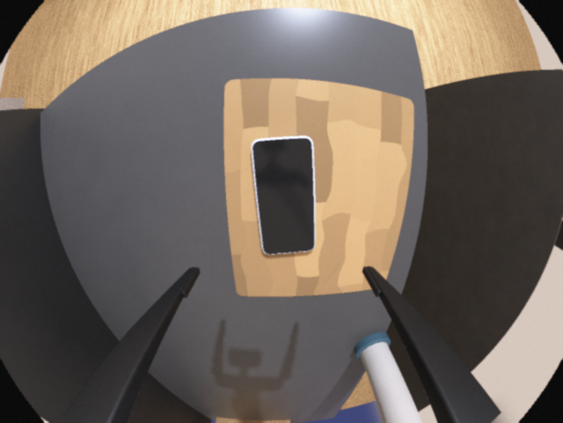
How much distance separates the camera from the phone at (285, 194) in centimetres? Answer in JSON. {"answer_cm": 23.1}
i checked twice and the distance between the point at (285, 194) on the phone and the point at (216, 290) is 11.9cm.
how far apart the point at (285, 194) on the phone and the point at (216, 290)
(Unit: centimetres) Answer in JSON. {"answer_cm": 11.9}
